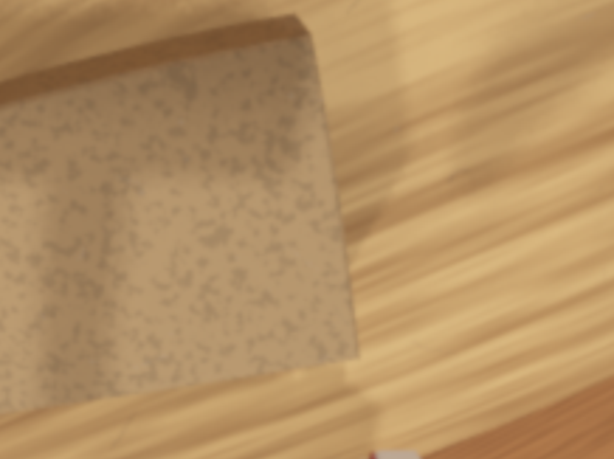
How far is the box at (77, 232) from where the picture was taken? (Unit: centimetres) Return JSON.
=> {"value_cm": 12.6}
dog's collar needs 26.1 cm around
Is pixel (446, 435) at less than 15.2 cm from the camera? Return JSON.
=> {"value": false}
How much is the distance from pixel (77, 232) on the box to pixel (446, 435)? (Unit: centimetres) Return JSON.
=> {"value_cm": 12.3}
